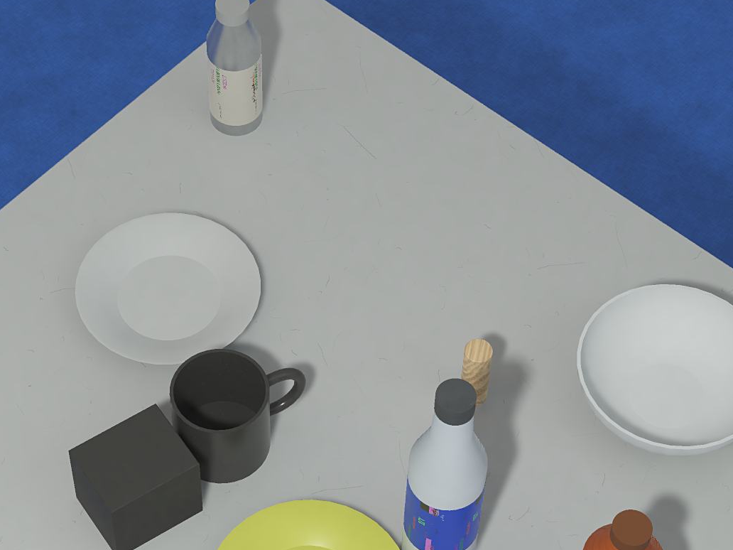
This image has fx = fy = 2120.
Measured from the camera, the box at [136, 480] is 166 centimetres away.
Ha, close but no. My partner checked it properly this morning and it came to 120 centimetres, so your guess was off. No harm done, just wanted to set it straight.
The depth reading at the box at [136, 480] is 120 centimetres.
